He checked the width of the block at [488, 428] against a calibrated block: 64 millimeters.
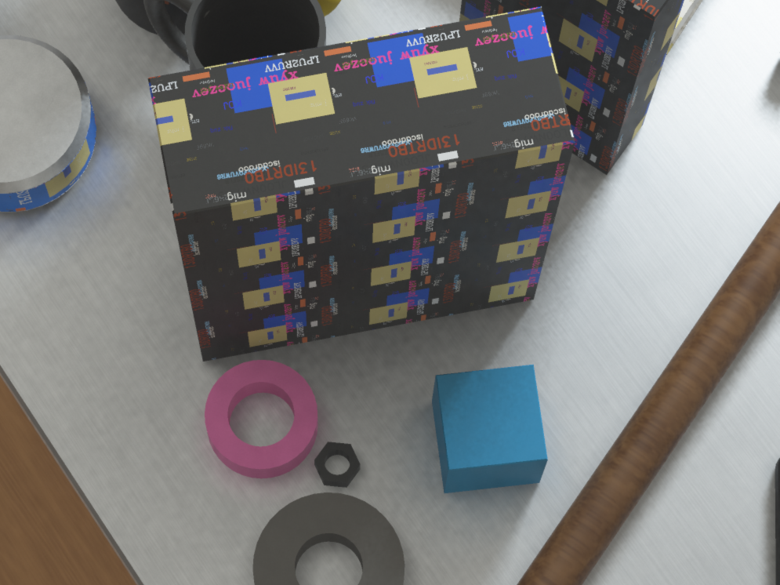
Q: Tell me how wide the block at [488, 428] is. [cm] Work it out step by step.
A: Real span ≈ 6.4 cm (as stated)
So the width is 6.4 cm.
